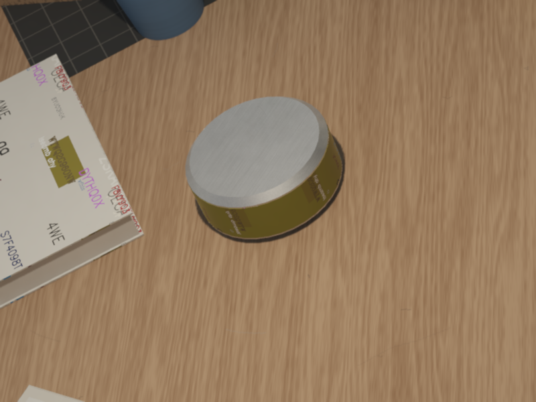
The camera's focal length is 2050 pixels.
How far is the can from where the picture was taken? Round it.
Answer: About 45 inches
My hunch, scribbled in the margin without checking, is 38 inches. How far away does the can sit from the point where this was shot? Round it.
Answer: About 45 inches
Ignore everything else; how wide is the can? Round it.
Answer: About 3 inches
